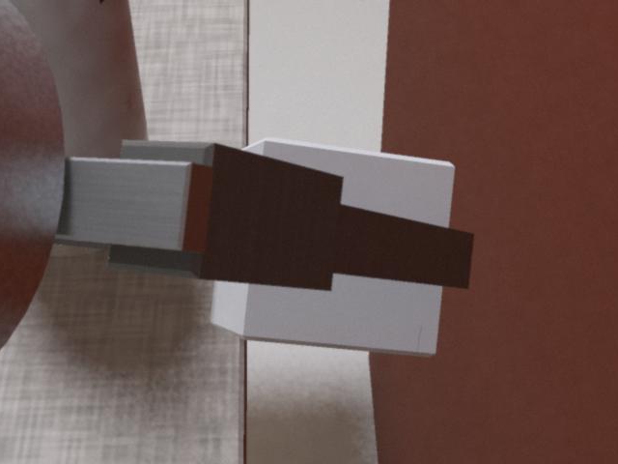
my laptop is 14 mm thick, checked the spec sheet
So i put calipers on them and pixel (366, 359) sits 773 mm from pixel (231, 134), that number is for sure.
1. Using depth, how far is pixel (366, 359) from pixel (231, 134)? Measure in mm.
773
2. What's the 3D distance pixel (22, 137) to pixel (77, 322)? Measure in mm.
306
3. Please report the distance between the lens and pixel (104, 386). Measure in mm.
425
